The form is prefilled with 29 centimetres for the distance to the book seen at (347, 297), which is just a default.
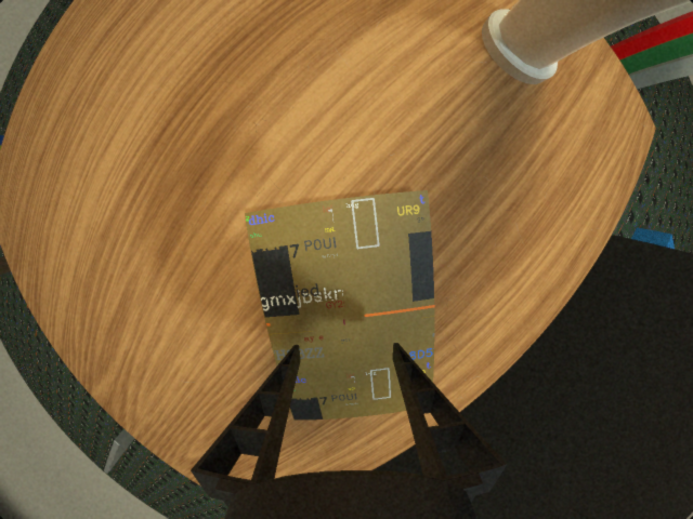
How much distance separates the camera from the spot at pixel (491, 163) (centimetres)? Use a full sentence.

The spot at pixel (491, 163) is at a depth of 21 centimetres.

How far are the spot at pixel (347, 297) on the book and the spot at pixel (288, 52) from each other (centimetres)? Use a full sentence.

The vector from the spot at pixel (347, 297) on the book to the spot at pixel (288, 52) has a length of 22.7 centimetres.

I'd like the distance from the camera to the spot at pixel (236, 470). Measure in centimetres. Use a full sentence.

The spot at pixel (236, 470) has a depth from the camera of 29.7 centimetres.

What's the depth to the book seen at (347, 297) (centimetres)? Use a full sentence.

The distance from the camera to the book seen at (347, 297) is 21.1 centimetres.

